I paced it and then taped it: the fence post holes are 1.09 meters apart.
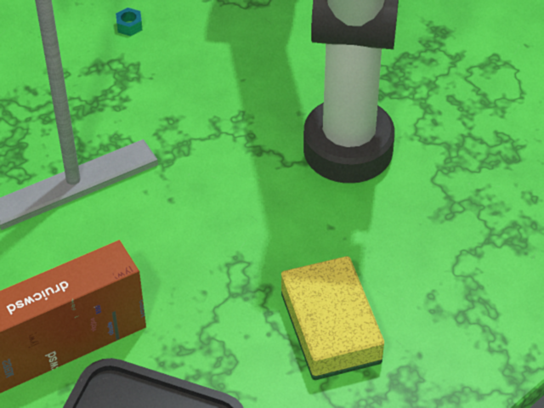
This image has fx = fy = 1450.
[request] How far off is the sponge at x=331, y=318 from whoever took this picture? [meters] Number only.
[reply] 1.22
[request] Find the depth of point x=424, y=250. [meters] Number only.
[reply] 1.31
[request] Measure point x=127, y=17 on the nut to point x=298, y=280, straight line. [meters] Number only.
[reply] 0.4
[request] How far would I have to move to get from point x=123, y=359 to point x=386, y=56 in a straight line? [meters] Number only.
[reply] 0.44
